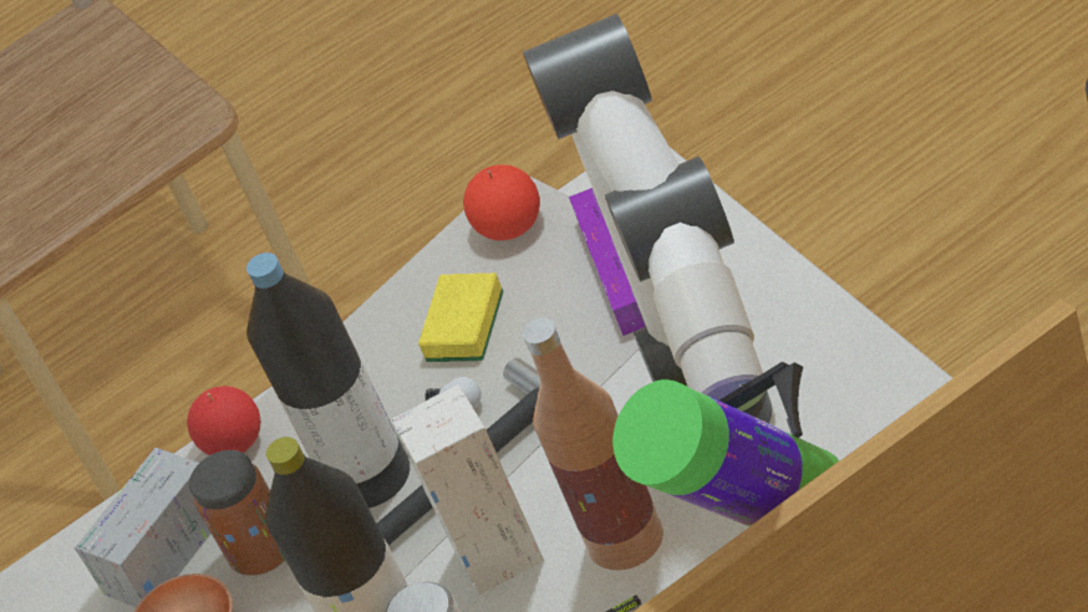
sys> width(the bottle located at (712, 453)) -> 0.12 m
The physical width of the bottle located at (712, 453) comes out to 0.12 m.
